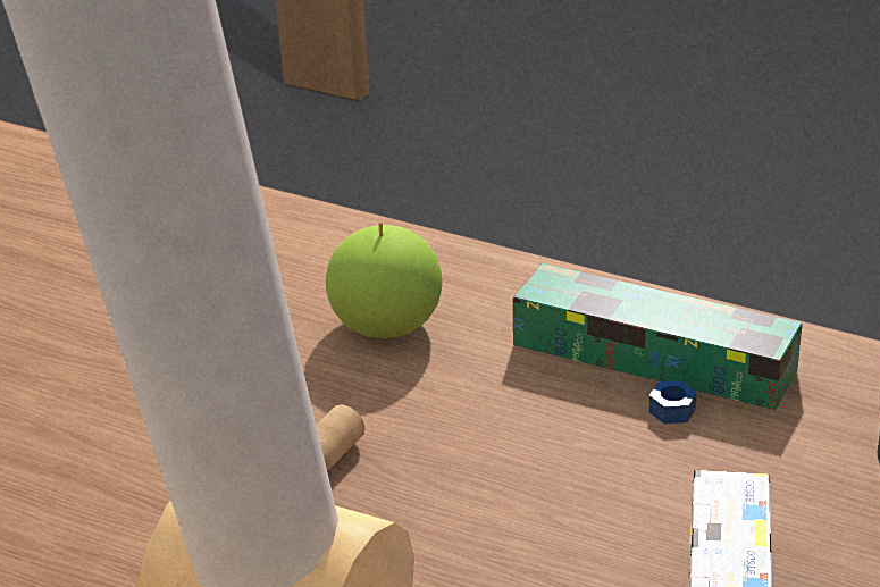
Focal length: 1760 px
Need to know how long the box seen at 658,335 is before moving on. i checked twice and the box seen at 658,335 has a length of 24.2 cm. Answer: 24.2 cm
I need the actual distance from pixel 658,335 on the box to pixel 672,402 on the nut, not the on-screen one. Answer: about 6.1 cm
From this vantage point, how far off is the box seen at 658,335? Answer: about 142.7 cm
